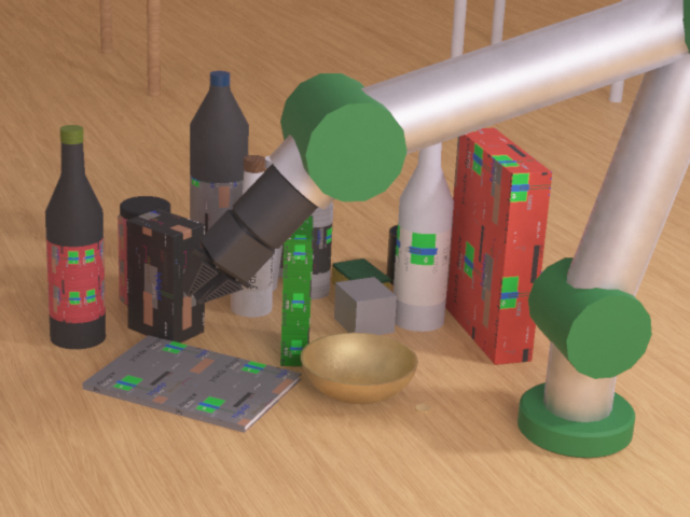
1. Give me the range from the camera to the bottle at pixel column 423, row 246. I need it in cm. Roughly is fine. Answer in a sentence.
The camera sees the bottle at pixel column 423, row 246 at a depth of 194 cm.
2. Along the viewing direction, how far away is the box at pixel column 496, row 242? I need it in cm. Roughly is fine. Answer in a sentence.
The box at pixel column 496, row 242 sits 186 cm from the camera.
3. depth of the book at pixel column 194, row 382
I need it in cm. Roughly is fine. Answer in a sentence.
Seen from the camera, the book at pixel column 194, row 382 lies at a depth of 180 cm.
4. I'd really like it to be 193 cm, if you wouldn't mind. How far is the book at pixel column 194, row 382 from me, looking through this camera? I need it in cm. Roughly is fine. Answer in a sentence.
The book at pixel column 194, row 382 sits 180 cm from the camera.
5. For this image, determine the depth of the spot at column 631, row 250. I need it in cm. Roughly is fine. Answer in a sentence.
The camera sees the spot at column 631, row 250 at a depth of 162 cm.
